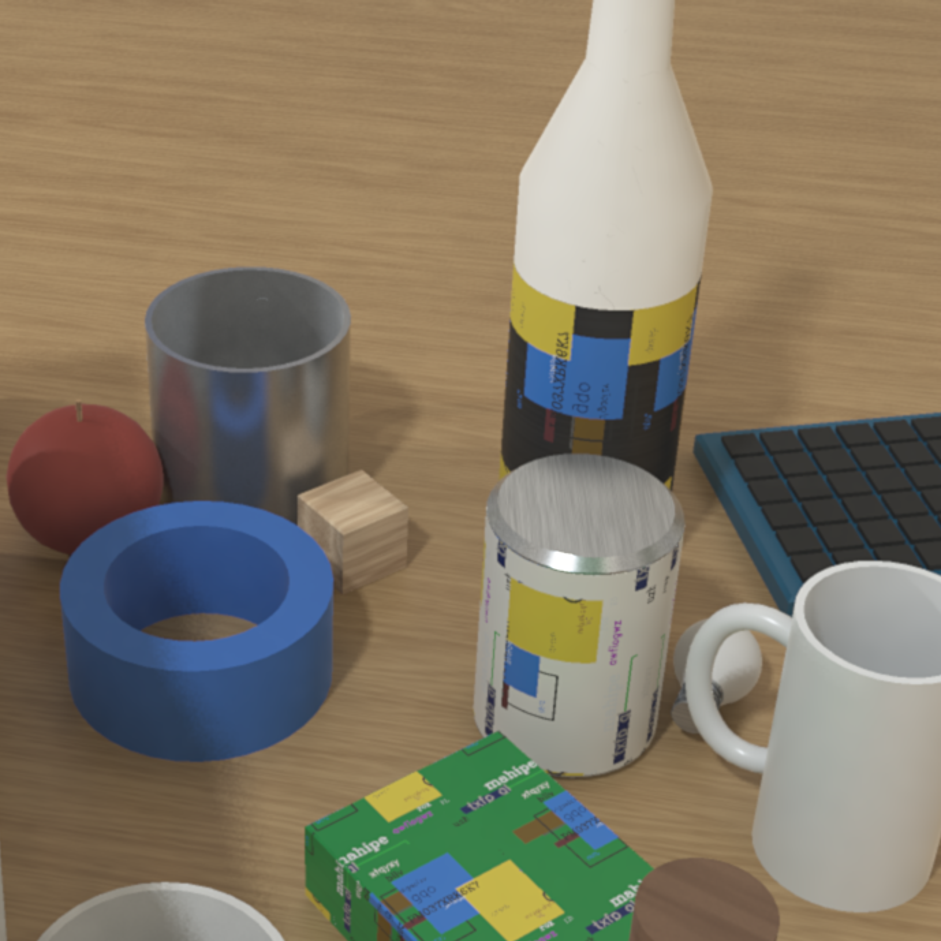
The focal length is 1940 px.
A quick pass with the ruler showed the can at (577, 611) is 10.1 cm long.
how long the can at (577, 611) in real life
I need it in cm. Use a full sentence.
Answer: The span of the can at (577, 611) along its longest direction is 10.1 cm.
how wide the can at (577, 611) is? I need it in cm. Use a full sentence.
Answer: The true width of the can at (577, 611) is 5.8 cm.
